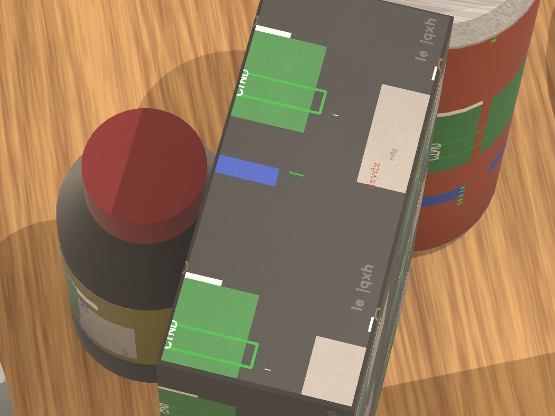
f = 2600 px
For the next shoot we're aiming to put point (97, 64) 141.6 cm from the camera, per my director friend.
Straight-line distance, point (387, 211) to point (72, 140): 20.2 cm.
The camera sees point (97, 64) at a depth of 73.3 cm.
